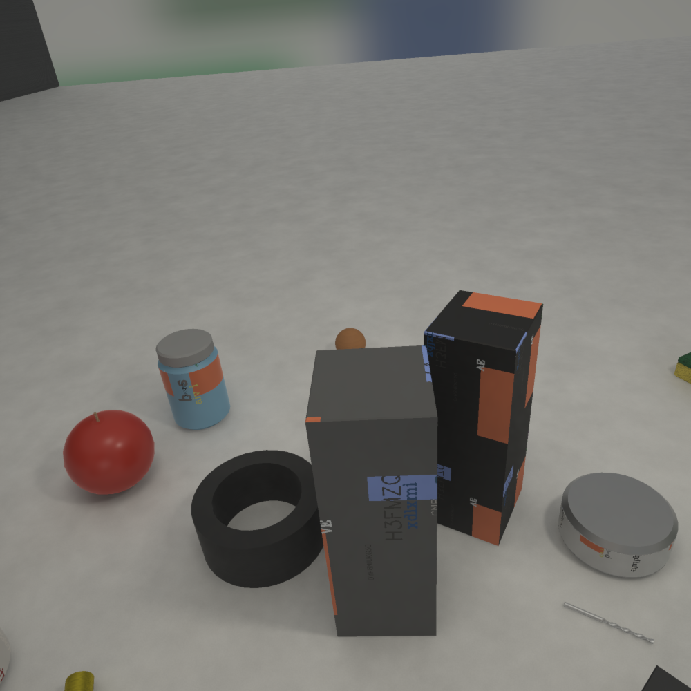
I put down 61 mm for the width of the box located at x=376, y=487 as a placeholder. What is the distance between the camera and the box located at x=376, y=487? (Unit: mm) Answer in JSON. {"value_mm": 331}
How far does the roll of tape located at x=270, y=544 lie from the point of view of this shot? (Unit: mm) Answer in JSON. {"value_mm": 430}
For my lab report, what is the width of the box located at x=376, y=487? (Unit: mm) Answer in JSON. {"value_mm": 71}
